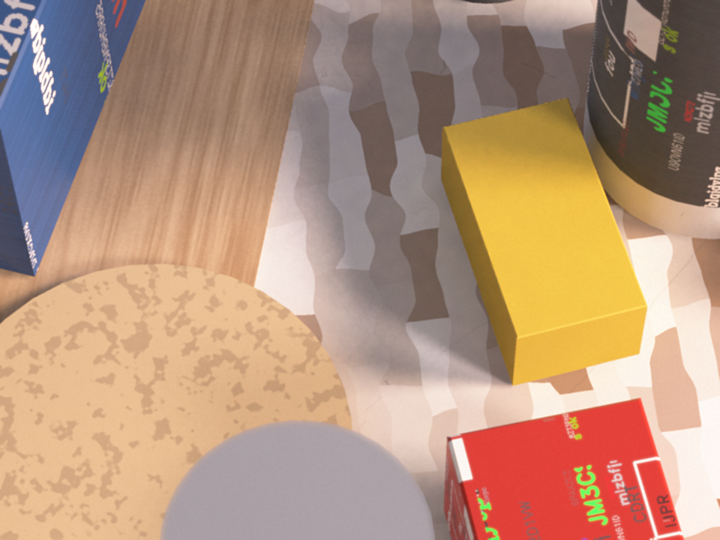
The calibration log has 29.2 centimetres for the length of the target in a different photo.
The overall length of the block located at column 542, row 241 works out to 6.6 centimetres.
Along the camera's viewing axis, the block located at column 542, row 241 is 62.8 centimetres out.
